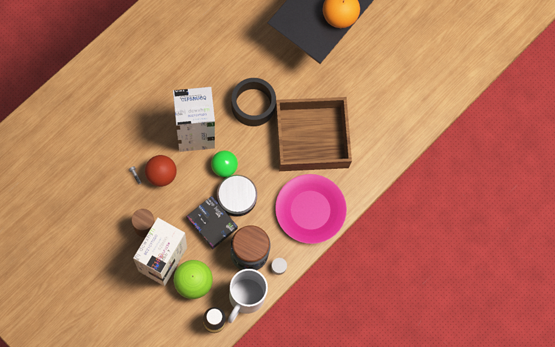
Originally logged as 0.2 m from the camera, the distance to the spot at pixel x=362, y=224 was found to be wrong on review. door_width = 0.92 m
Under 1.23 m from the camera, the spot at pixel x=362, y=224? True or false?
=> False.
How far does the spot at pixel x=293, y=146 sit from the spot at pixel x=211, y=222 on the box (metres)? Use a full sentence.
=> A string stretched from the spot at pixel x=211, y=222 on the box to the spot at pixel x=293, y=146 would measure 0.25 m.
